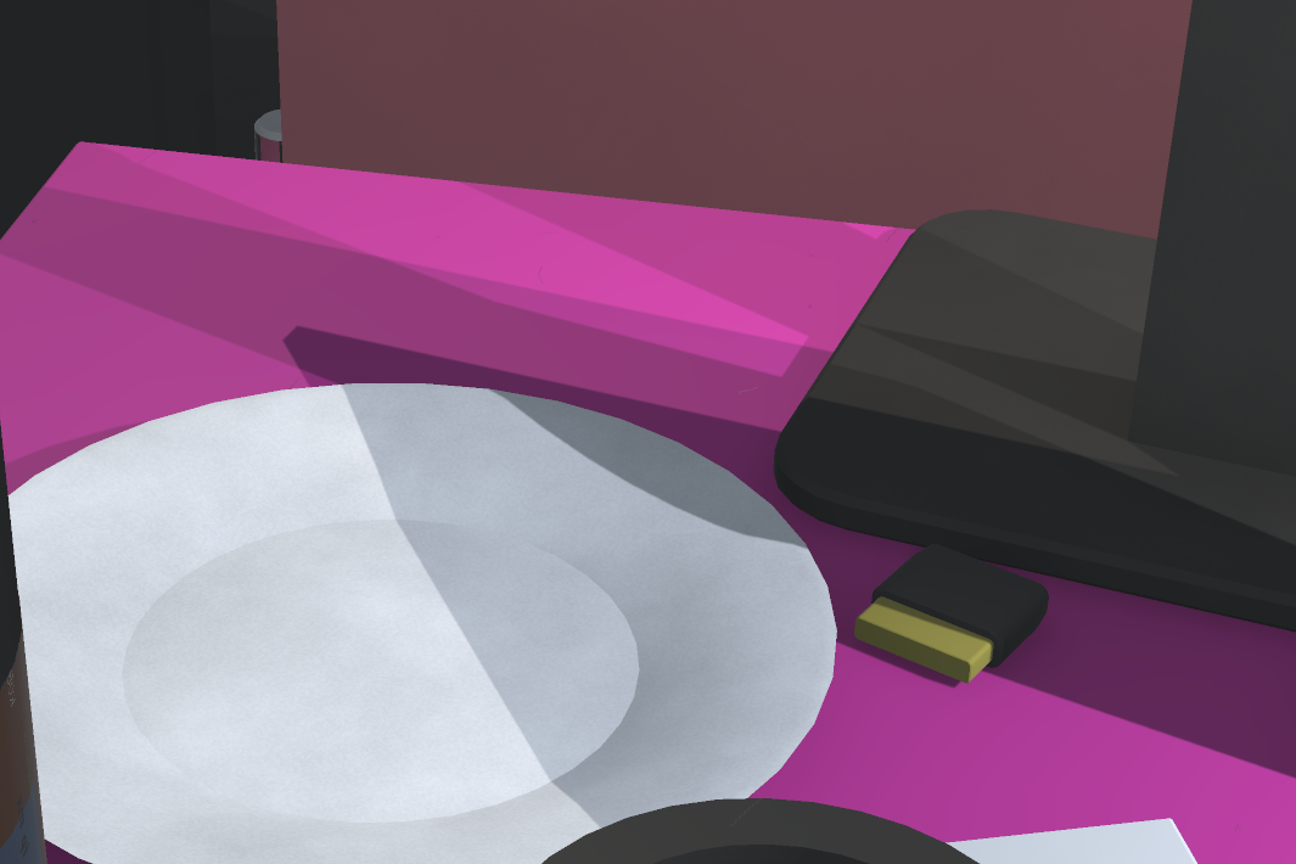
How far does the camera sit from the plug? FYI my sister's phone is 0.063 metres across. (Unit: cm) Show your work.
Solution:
Physical span ≈ 3.5 cm
Opposite edges: (882, 584), (1022, 641)
Span in pixels = √((1022 - 882)² + (641 - 584)²) = 151 px
Focal length ≈ 2810 px
Depth = focal length × physical span / span in pixels = 2810 × 3.5 / 151 = 65.1 cm
